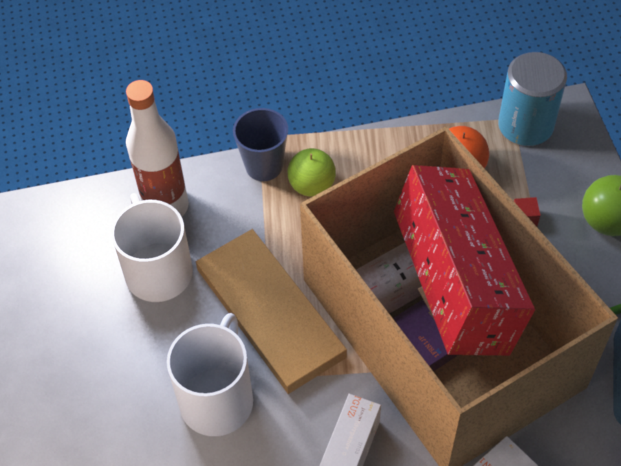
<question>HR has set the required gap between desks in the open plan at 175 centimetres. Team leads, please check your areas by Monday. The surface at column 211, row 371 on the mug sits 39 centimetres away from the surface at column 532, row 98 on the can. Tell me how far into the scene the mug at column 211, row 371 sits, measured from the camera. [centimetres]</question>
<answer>That's 98 centimetres.</answer>
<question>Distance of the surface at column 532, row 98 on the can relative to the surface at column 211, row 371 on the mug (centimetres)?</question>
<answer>It's 39 centimetres, as stated.</answer>
